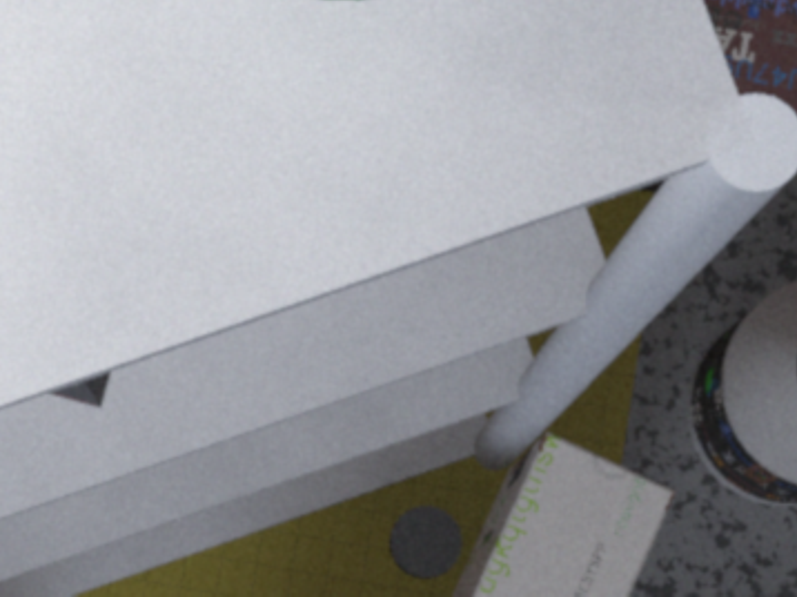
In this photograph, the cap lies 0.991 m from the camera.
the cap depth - 0.991 m.
